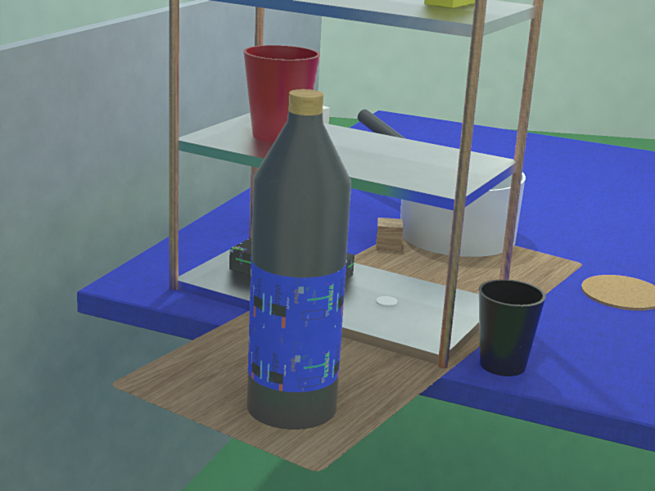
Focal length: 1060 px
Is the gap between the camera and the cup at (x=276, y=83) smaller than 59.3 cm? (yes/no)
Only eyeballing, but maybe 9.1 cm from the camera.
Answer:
No
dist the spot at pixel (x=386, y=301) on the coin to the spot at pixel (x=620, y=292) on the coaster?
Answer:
It's about 31.3 cm.
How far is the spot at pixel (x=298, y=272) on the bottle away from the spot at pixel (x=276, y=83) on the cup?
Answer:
roughly 32.9 cm
